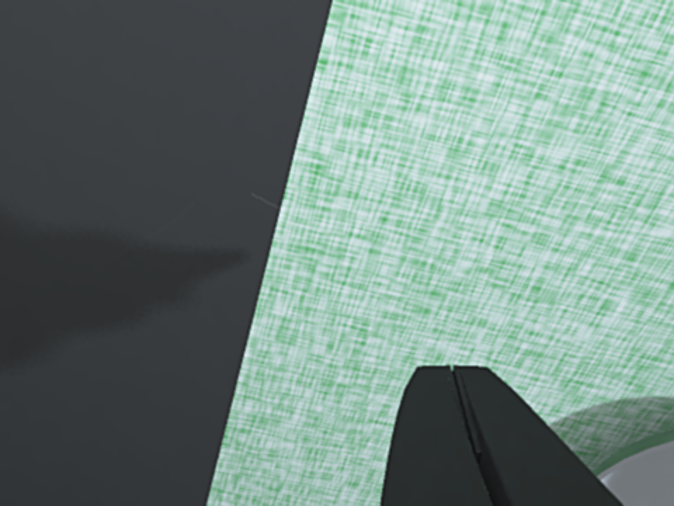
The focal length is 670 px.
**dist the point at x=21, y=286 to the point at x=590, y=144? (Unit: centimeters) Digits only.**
22

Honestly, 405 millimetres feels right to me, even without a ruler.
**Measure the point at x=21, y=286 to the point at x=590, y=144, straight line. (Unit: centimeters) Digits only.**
22

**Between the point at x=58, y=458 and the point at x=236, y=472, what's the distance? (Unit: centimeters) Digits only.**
8.7

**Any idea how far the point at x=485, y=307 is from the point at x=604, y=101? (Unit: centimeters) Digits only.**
8.8

